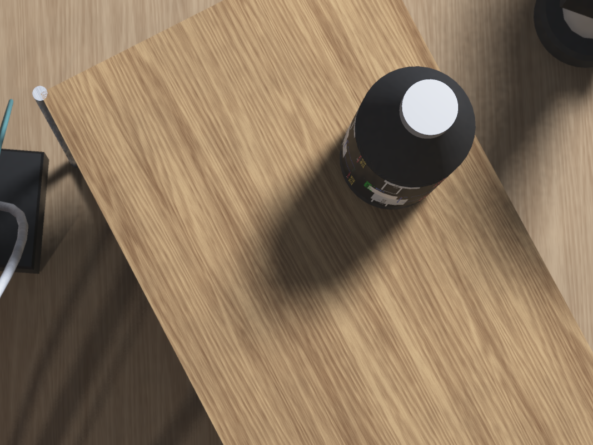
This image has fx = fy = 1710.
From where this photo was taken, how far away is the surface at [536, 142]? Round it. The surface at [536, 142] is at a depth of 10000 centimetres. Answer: Roughly 142 centimetres. The 10000 centimetres figure must have the wrong number or unit.
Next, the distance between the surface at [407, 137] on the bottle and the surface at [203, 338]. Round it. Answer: About 22 centimetres
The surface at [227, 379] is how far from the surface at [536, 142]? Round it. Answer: About 45 centimetres
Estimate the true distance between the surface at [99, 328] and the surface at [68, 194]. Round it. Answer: About 11 centimetres
